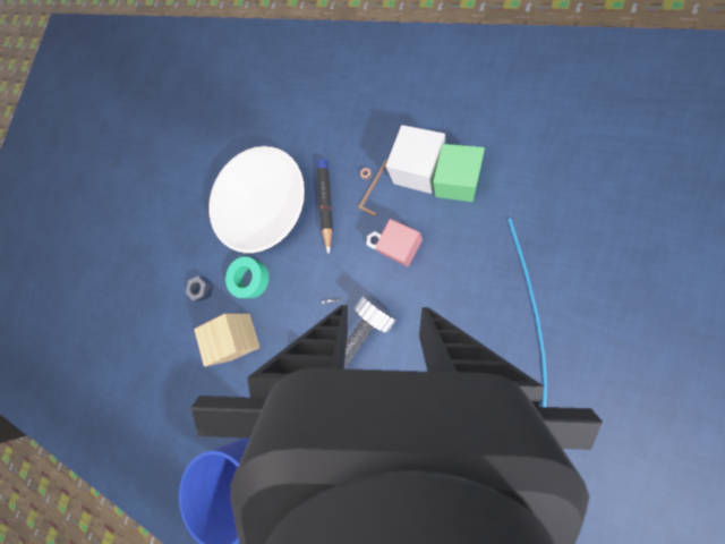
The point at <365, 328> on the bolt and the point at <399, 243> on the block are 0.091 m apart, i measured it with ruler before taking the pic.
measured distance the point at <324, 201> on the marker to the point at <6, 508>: 2.123 m.
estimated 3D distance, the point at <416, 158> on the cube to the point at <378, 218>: 0.077 m.
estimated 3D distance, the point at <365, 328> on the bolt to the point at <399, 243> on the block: 0.091 m.
